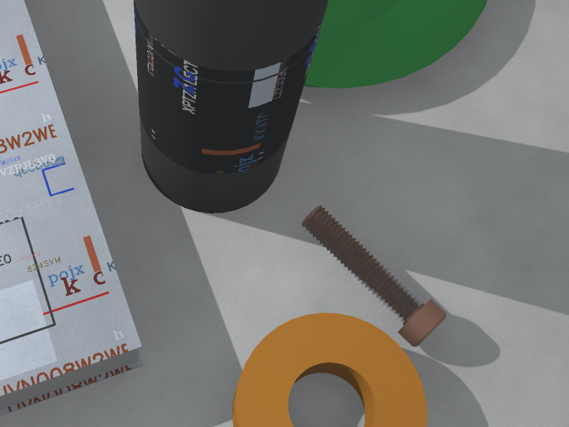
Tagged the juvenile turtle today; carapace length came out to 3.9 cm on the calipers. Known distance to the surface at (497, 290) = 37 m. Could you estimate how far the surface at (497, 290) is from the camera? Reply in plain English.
That 37 m doesn't fit this picture. I'd estimate 37 cm.
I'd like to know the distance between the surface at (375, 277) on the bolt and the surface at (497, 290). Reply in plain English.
It's about 5 cm.
